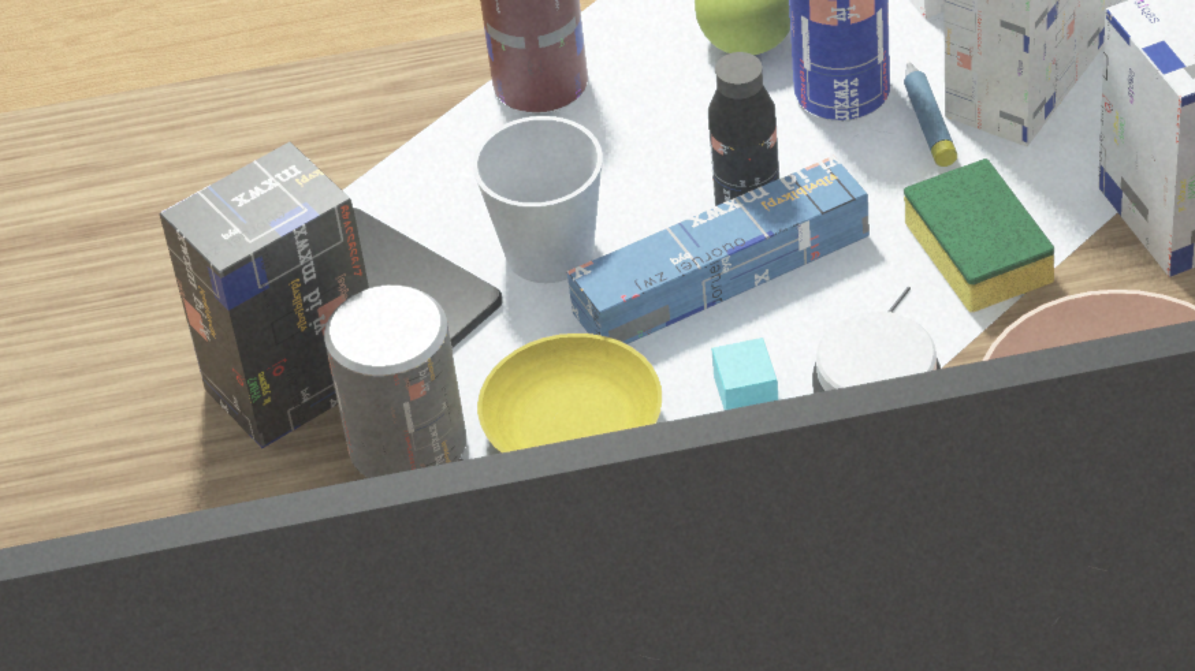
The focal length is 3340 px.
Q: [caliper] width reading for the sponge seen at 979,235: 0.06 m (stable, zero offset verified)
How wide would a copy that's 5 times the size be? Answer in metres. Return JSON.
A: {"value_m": 0.3}
